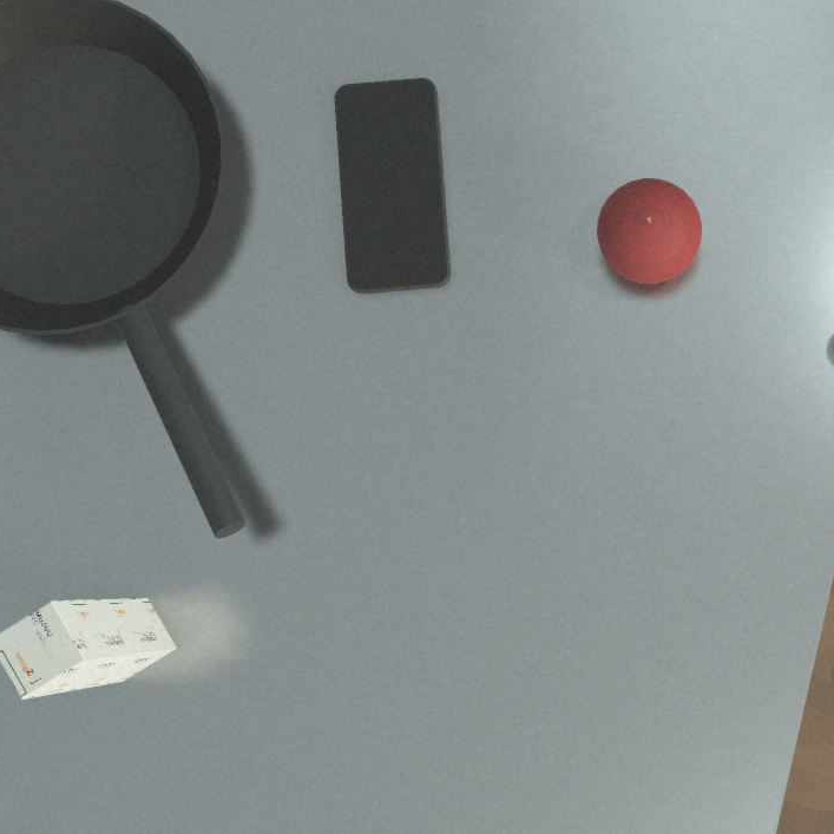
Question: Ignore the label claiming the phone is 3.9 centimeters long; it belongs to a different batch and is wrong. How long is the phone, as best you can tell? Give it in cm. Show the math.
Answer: Depth ≈ 133.5 cm
Edges: (384, 81), (400, 291)
Apparent span = √((400 - 384)² + (291 - 81)²) = 211 px
Focal length ≈ 1900 px
Actual span = depth × apparent span / focal length = 133.5 × 211 / 1900 = 14.8 cm
